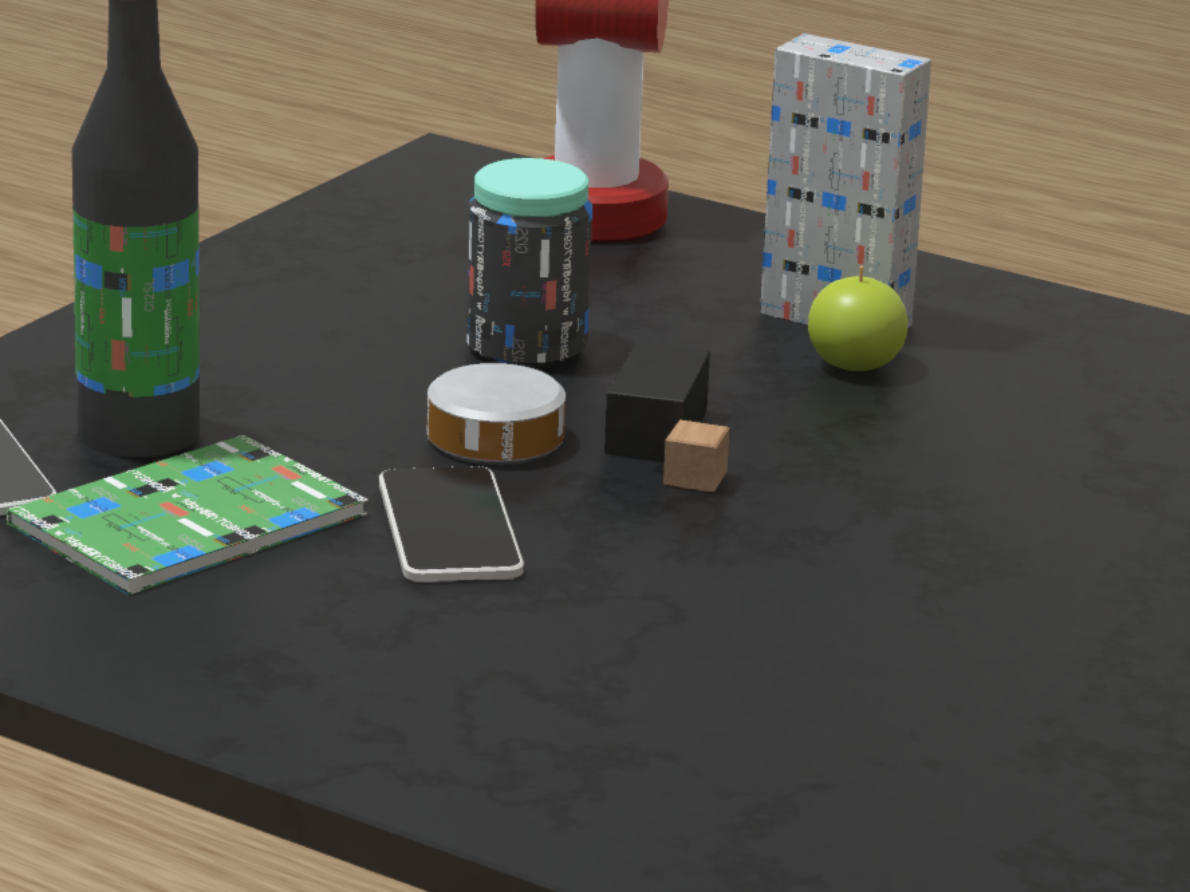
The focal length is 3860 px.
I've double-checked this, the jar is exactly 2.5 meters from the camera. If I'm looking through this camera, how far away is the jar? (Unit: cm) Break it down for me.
Depth = 250.0 cm (your figure)
No estimate is needed, so the answer is 250.0 cm.
